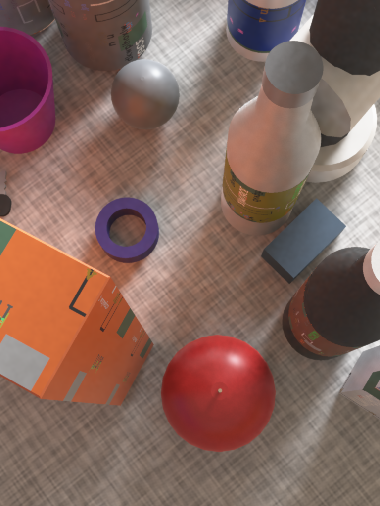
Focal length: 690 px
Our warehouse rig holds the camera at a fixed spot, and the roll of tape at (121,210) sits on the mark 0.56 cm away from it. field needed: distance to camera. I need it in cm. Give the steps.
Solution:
0.56 cm can't be right, so I'll go by the picture.
Actual span ≈ 5.0 cm
Opposite edges: (96, 237), (156, 222)
Span in the image = √((156 − 96)² + (237 − 222)²) = 62 px
Distance = focal length × actual span ÷ span in the image = 690 × 5.0 ÷ 62 = 55.6 cm
